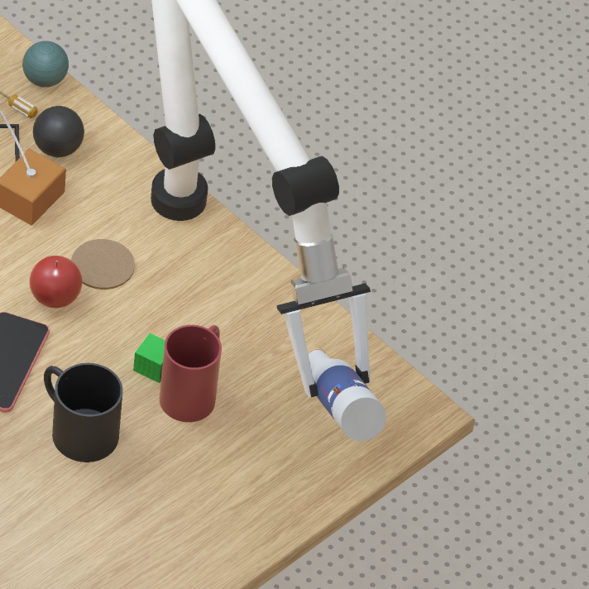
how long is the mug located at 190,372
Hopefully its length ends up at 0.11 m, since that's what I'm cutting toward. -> 0.13 m
